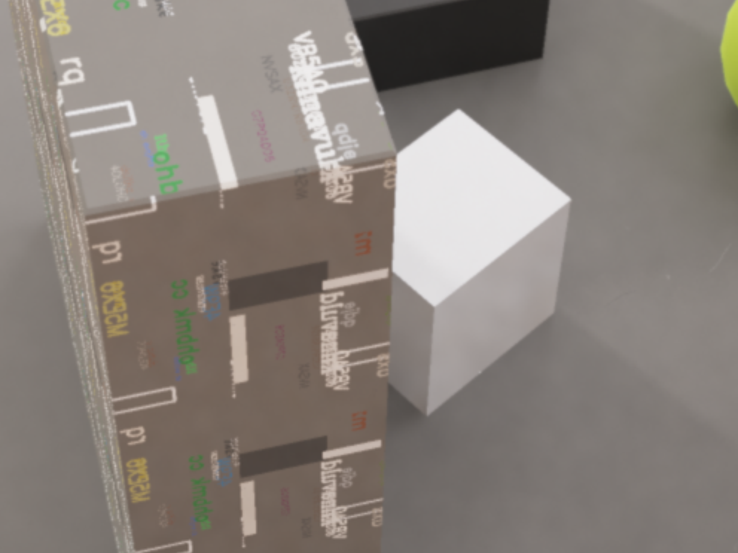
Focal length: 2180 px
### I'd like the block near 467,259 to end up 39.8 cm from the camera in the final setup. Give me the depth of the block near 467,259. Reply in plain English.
The block near 467,259 has a depth from the camera of 64.8 cm.

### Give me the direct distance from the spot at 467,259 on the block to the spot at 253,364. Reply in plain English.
As the crow flies, the spot at 467,259 on the block to the spot at 253,364 is 22 cm.

